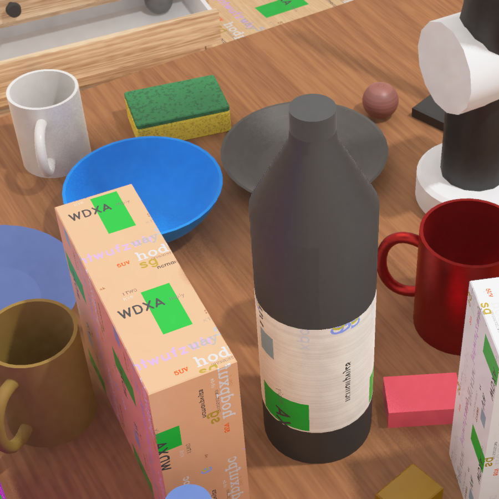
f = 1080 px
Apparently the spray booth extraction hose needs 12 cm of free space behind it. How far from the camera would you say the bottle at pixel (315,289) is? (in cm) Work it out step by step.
Physical size ~ 8.5 cm
Edge pixels: (254, 278), (376, 278)
Size in the image = 376 - 254 = 122 px
Distance from the camera = focal length * physical size / size in the image = 1080 * 8.5 / 122 = 75.2 cm
